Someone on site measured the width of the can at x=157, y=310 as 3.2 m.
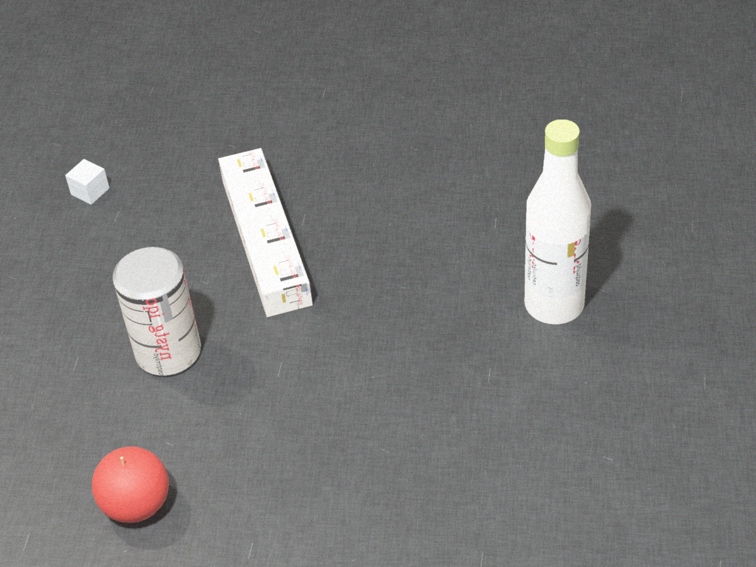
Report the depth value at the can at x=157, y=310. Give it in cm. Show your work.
3.2 m can't be right, so I'll go by the picture.
Real span: about 6.4 cm
Edge pixels: (124, 319), (191, 303)
Apparent span = sqrt((191 - 124)^2 + (319 - 303)^2) = 69 px
Focal length: about 1470 px
Depth = focal length * real span / apparent span = 1470 * 6.4 / 69 = 136.3 cm
